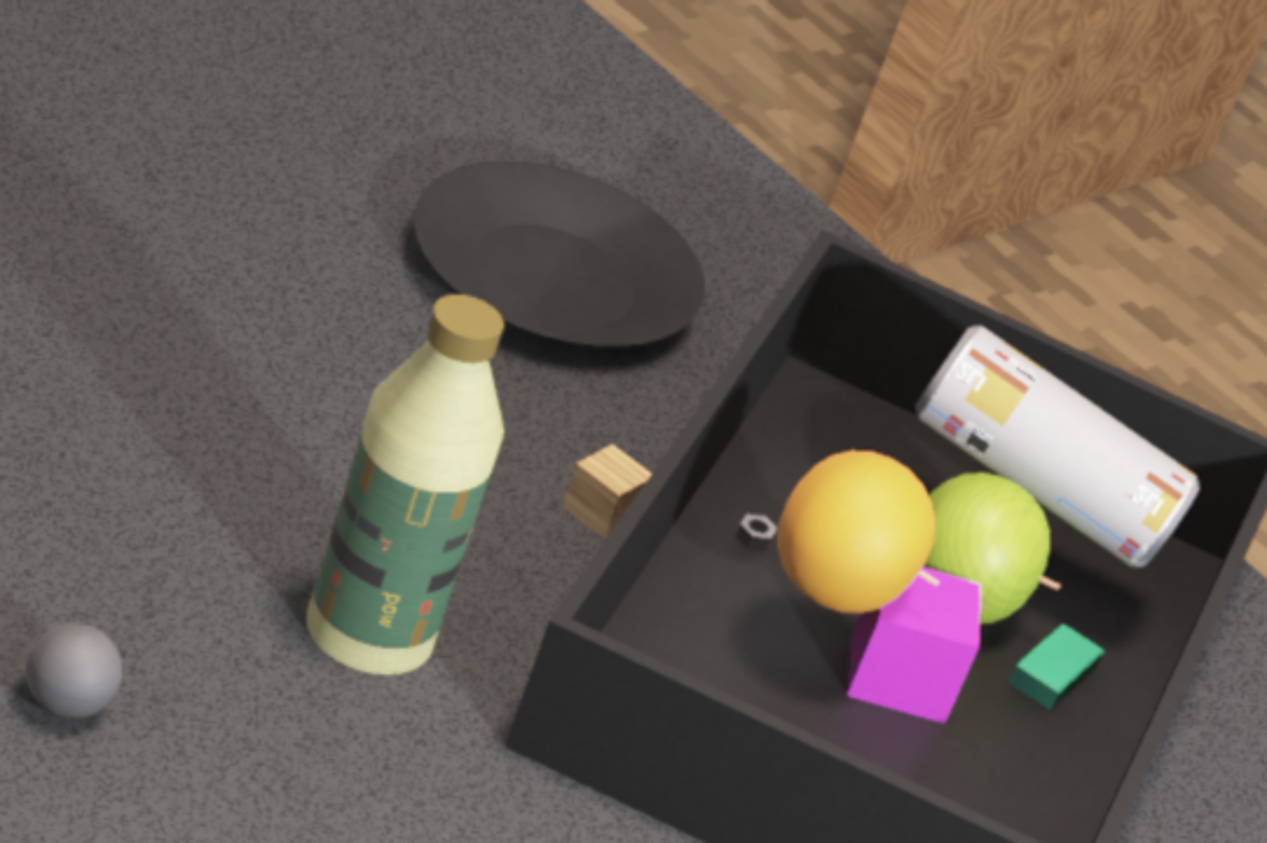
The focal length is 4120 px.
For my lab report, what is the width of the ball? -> Approximately 0.04 m
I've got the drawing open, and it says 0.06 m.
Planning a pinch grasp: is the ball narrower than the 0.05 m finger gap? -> No
